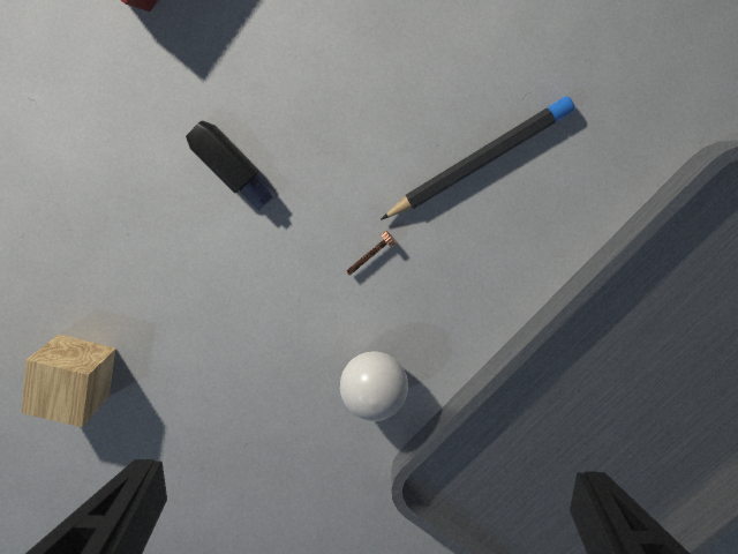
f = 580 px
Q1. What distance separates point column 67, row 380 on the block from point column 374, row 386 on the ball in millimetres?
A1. 171

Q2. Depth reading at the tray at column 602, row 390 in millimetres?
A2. 355

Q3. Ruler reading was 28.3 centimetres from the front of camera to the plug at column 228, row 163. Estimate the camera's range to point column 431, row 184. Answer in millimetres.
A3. 289

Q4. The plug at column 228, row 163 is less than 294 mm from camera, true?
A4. yes

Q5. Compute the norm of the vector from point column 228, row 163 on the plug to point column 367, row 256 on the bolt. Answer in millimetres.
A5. 83

